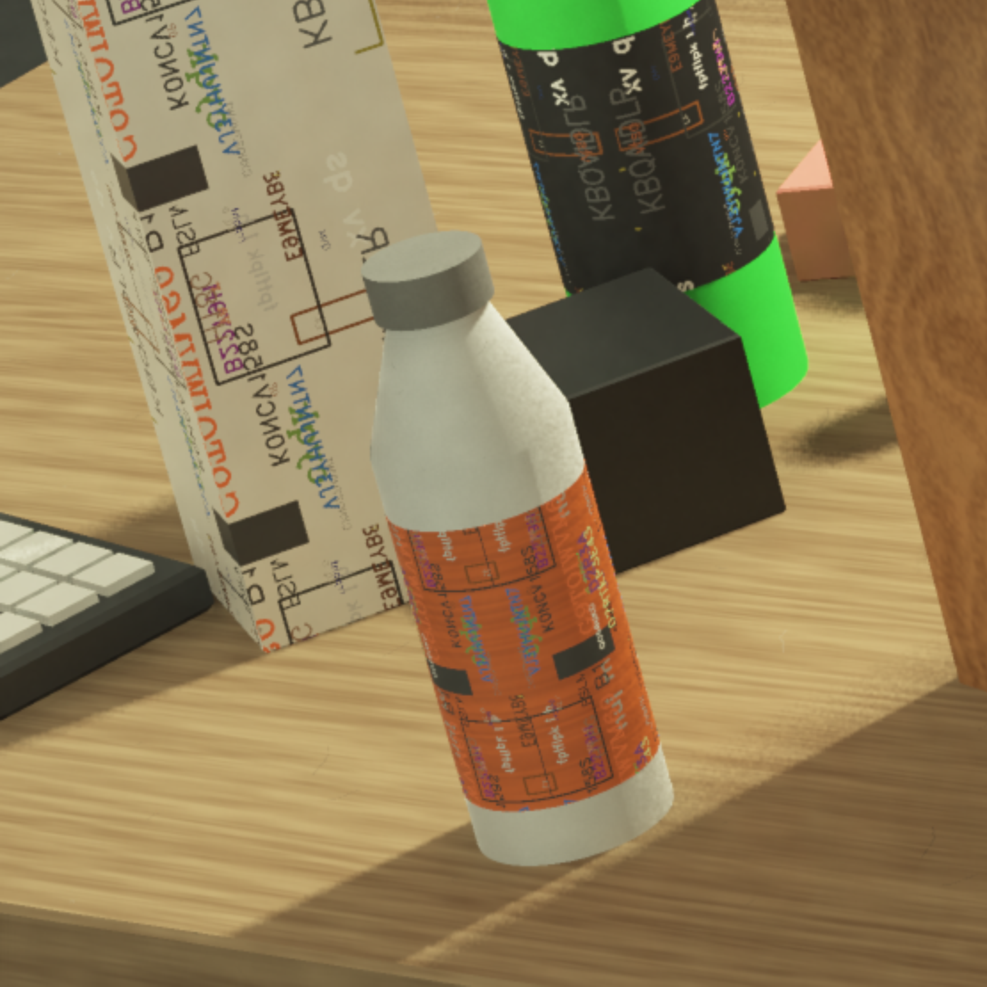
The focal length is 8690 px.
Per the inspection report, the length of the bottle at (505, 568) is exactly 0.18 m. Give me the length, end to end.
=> The longest visible dimension of the bottle at (505, 568) is 0.18 m.
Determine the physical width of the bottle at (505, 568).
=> Edge to edge, the bottle at (505, 568) spans 0.06 m.
